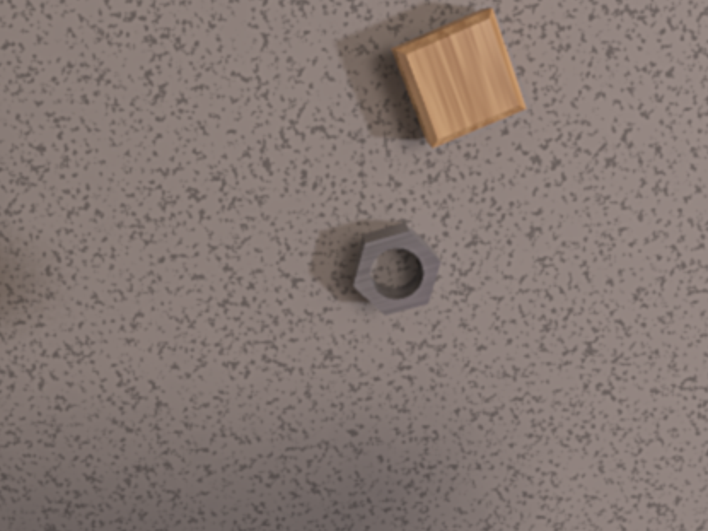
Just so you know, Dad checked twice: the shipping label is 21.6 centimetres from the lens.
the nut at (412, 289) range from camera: 19 centimetres.
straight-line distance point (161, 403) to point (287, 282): 4 centimetres.
